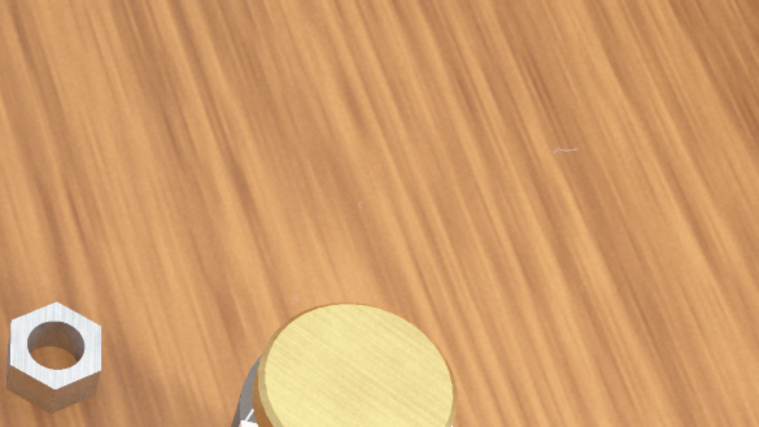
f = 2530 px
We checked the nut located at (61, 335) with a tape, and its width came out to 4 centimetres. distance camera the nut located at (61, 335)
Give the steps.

Physical size = 4.0 cm, as given
Opposite edges: (8, 358), (100, 358)
Size in the image = 100 - 8 = 92 px
Depth = focal length × physical size / size in the image = 2530 × 4.0 / 92 = 110.0 cm
